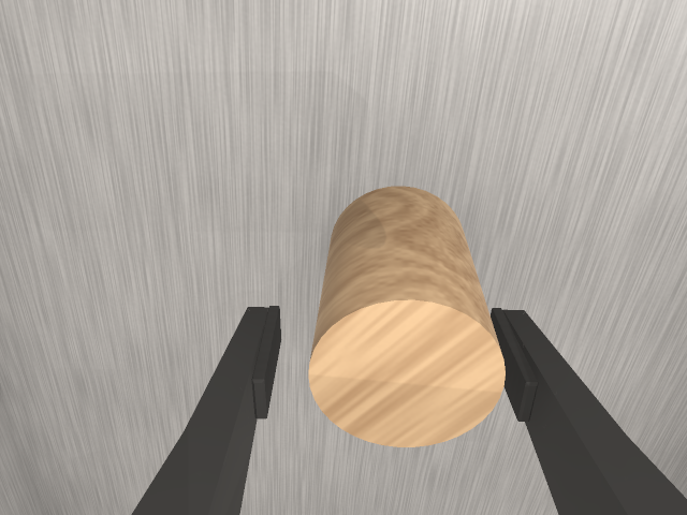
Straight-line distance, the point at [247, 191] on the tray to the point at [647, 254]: 0.1 m.
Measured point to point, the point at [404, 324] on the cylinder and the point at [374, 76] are 0.05 m apart.
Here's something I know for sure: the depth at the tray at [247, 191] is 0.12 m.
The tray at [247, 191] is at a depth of 0.12 m.
